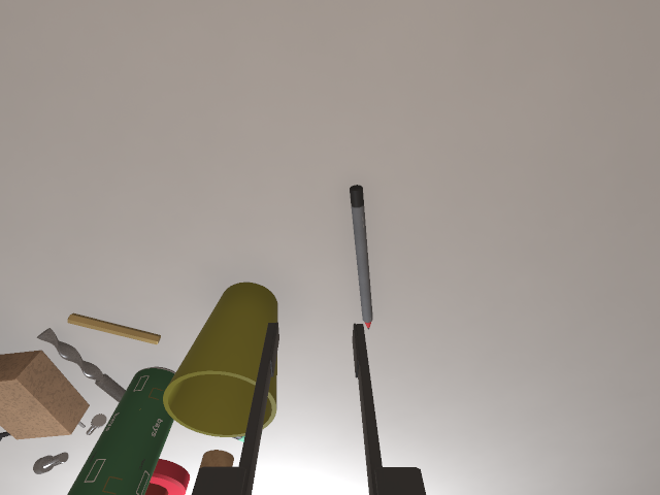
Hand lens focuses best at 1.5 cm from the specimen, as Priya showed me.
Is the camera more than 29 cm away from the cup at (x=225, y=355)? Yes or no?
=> No
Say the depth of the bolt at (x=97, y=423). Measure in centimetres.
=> 37.2 cm
